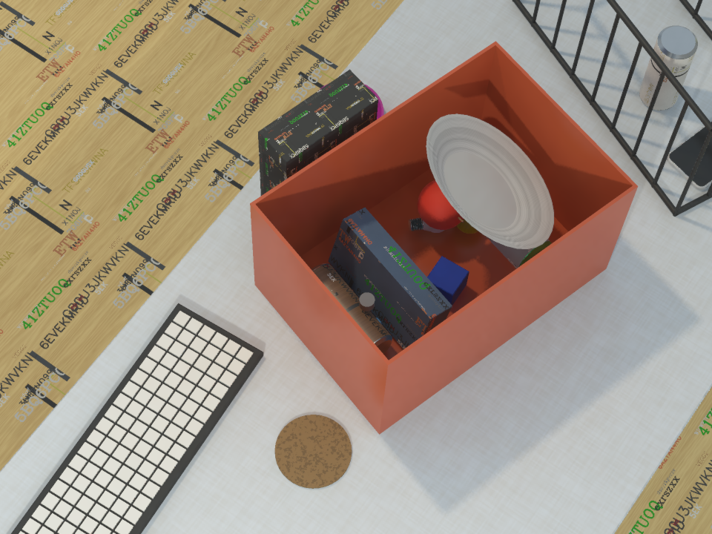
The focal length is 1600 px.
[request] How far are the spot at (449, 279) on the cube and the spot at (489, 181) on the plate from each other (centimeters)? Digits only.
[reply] 15
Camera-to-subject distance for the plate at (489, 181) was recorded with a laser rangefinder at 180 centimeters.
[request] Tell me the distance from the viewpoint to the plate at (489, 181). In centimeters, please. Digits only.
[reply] 180
